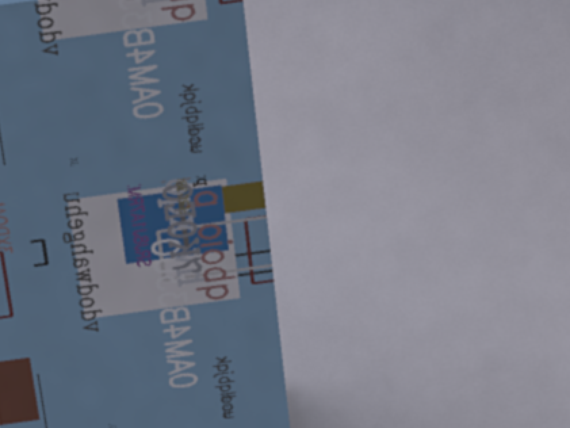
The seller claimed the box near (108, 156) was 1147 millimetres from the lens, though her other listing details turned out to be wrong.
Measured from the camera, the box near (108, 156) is 1152 millimetres away.
